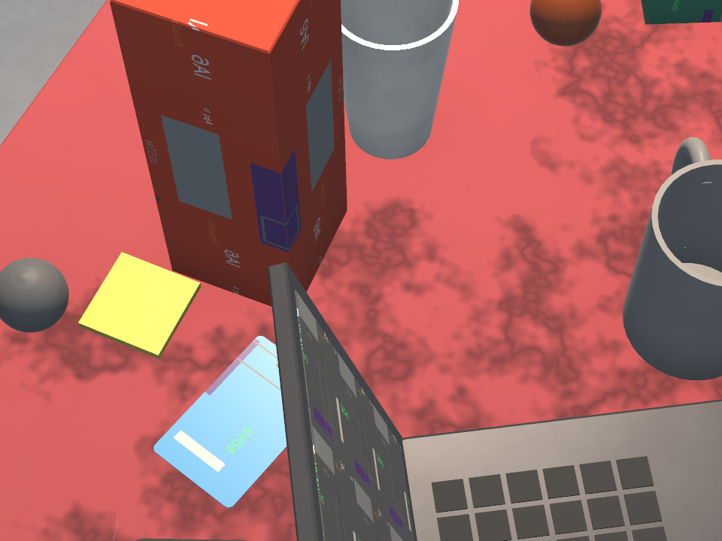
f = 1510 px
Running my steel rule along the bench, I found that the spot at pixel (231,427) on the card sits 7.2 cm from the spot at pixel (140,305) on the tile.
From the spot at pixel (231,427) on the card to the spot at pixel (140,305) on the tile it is 7.2 cm.
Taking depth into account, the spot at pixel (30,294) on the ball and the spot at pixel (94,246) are 5.5 cm apart.
